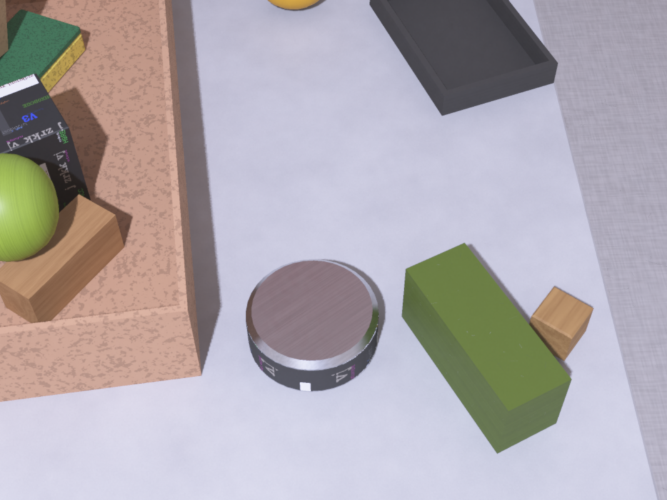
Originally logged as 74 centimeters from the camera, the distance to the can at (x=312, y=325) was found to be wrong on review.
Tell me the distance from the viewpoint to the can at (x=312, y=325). 63.7 centimeters
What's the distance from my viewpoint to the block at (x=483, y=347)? 60.4 centimeters
